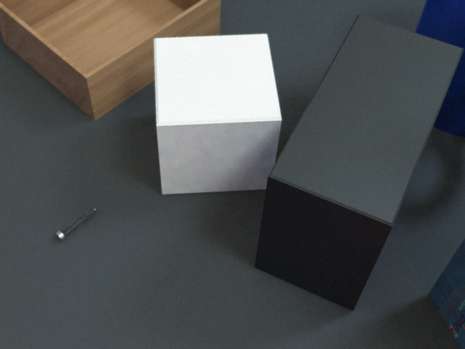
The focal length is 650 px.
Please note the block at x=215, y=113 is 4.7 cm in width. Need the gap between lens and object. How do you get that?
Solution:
True span = 4.7 cm (as stated)
Opposite edges: (156, 116), (280, 111)
Span in the image = √((280 - 156)² + (116 - 111)²) = 124 px
Distance from the camera = focal length × true span / span in the image = 650 × 4.7 / 124 = 24.6 cm
